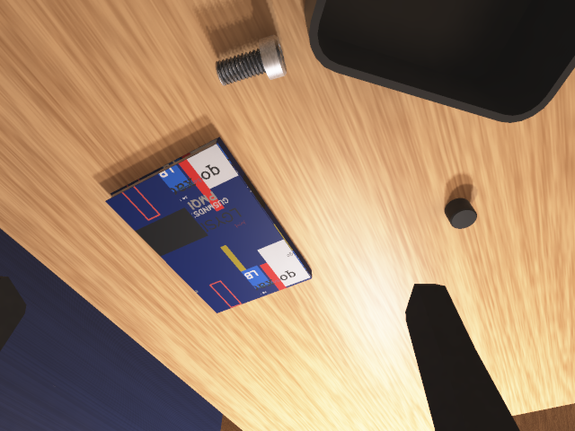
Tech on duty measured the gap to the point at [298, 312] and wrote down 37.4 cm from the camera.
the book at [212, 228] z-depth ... 29.7 cm
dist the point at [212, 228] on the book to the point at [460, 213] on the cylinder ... 18.7 cm
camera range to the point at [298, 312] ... 37.4 cm
